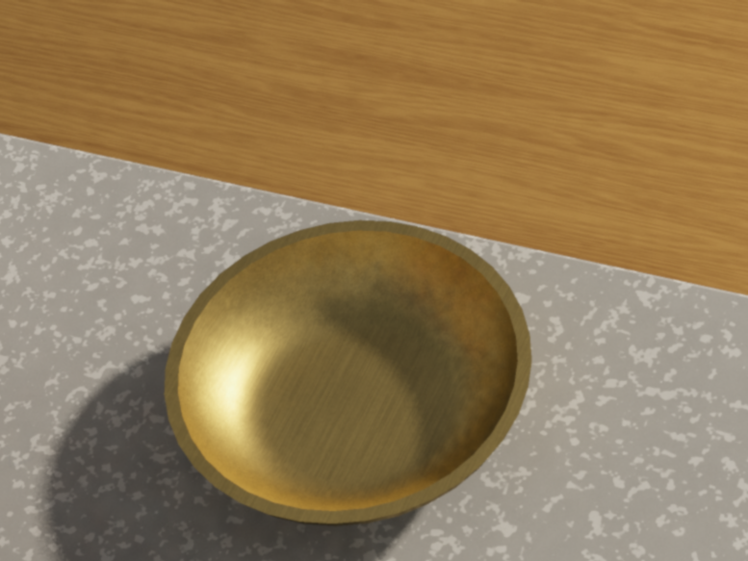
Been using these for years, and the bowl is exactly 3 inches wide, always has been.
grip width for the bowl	3 inches
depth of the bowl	20 inches
